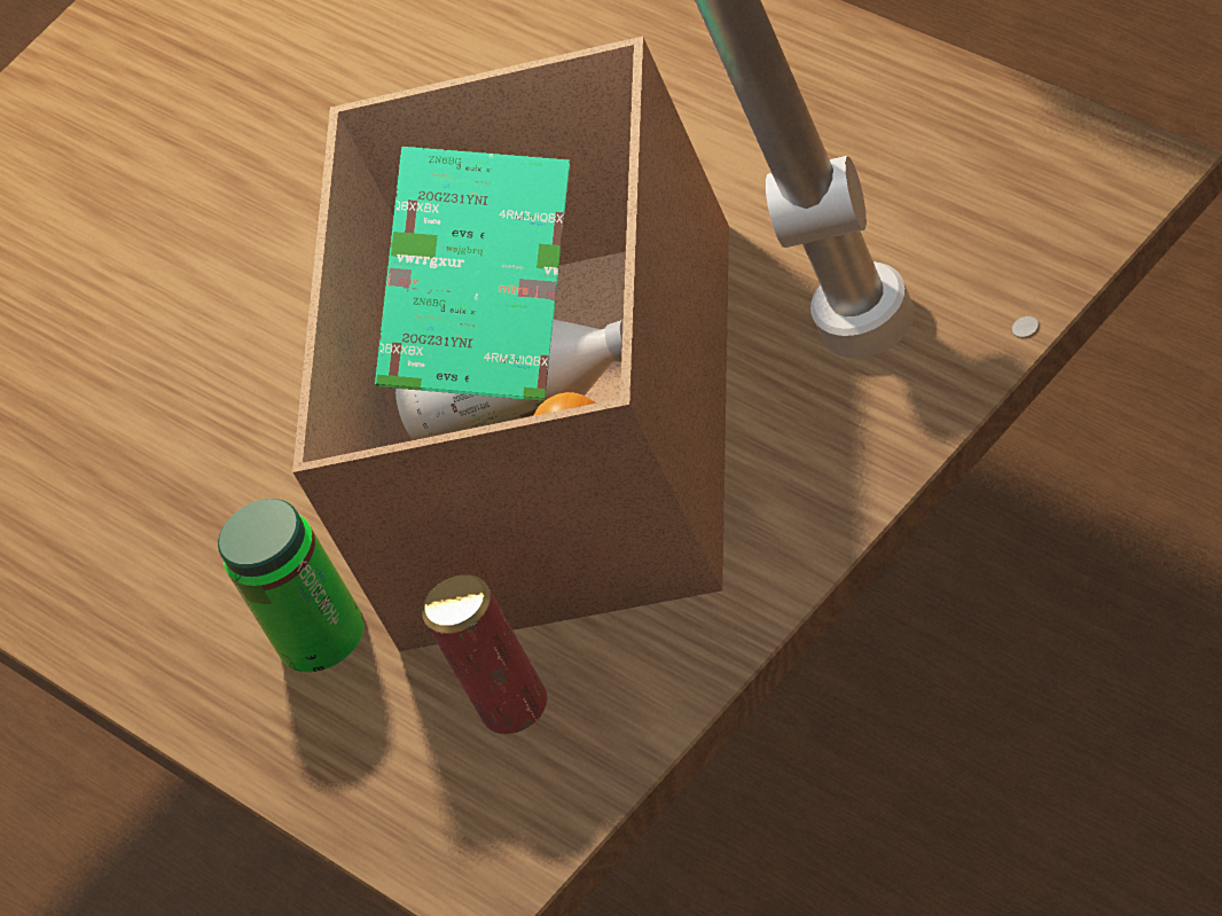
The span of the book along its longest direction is 0.19 metres.
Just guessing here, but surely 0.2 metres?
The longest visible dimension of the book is 0.19 metres.
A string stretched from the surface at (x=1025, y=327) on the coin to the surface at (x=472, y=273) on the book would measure 0.42 metres.
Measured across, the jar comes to 0.07 metres.
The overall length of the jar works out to 0.15 metres.
